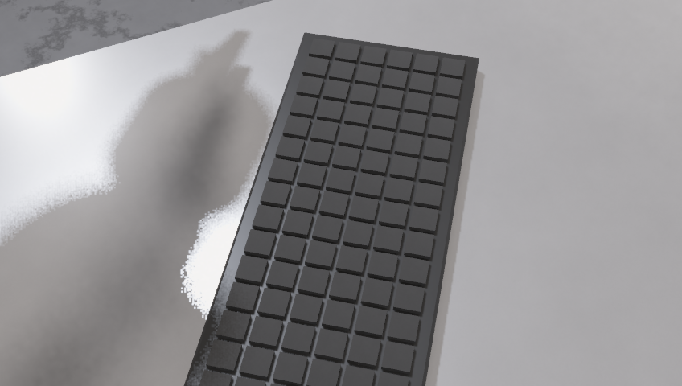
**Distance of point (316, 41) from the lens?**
24.5in

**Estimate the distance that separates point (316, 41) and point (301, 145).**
3.9in

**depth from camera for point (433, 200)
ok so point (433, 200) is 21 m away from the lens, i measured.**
Roughly 21.2in. The 21 m figure must have the wrong number or unit.

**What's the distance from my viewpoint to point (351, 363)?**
18.7in

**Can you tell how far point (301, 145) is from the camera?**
22.2in

